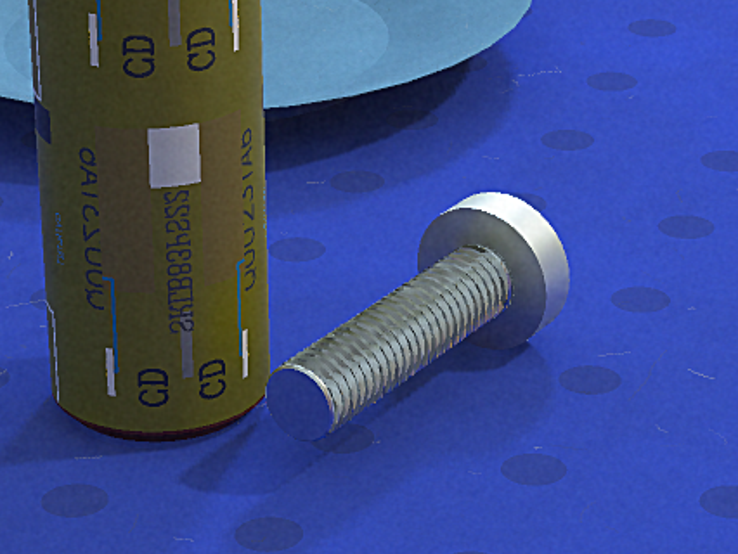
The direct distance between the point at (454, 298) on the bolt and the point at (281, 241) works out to 101mm.
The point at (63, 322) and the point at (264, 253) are 50mm apart.
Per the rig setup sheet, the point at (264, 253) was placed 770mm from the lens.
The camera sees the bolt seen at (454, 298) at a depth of 784mm.
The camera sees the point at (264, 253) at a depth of 770mm.
